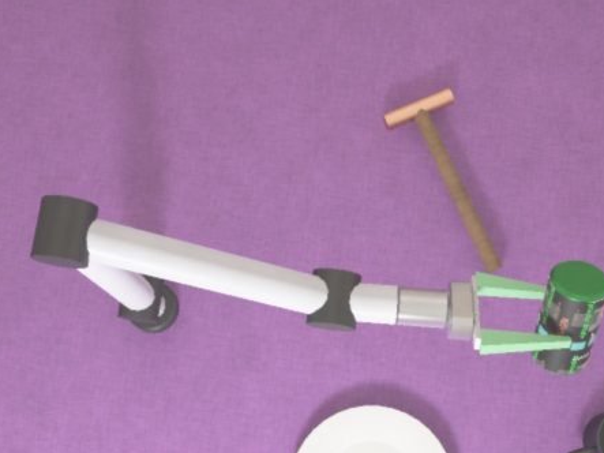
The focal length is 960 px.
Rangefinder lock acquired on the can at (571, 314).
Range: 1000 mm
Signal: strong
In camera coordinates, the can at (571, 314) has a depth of 1000 mm.
